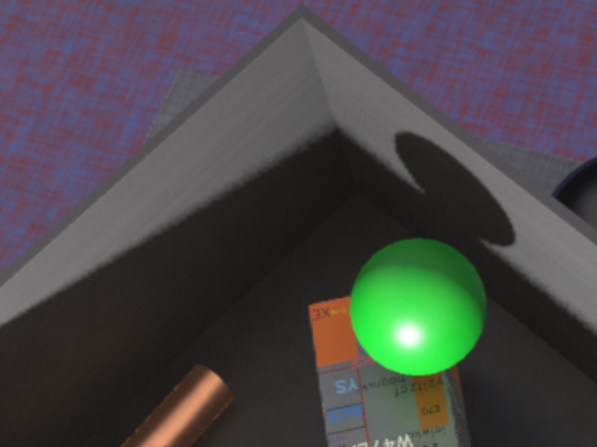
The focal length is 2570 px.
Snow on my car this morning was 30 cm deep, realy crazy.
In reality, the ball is 6 cm wide.
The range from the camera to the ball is 122 cm.
